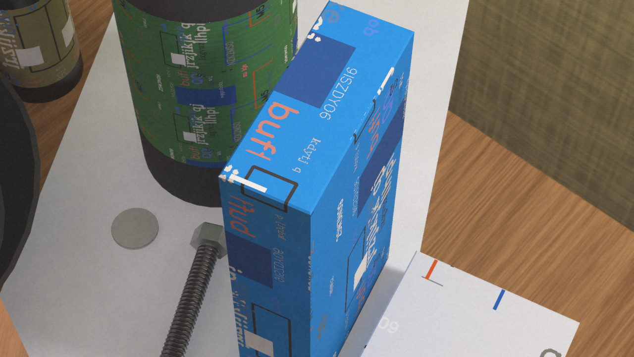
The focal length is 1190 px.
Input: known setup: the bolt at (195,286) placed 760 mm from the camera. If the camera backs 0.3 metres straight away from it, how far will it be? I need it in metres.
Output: 1.06
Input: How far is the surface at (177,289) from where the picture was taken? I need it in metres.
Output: 0.779
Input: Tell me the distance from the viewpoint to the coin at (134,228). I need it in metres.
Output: 0.8
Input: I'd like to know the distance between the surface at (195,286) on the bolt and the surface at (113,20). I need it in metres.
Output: 0.247
